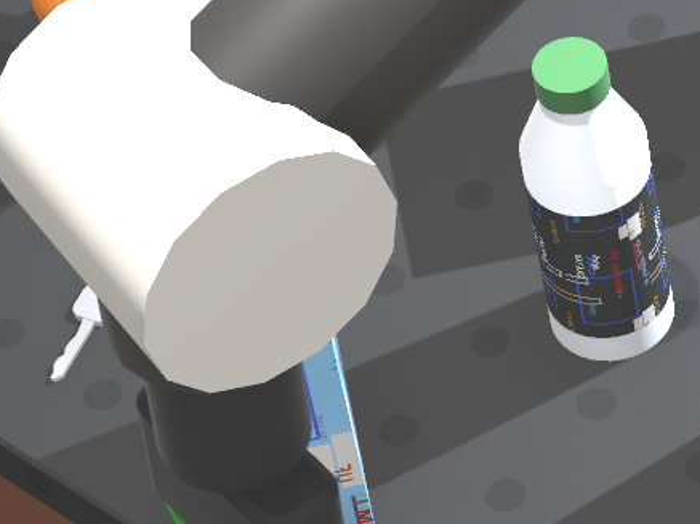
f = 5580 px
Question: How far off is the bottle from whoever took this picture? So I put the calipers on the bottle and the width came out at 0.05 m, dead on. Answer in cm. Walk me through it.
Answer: True size = 5.0 cm (your figure)
Endpoints: (528, 209), (653, 188)
Size in the image = √((653 − 528)² + (209 − 188)²) = 127 px
Distance = focal length × true size / size in the image = 5580 × 5.0 / 127 = 219.7 cm
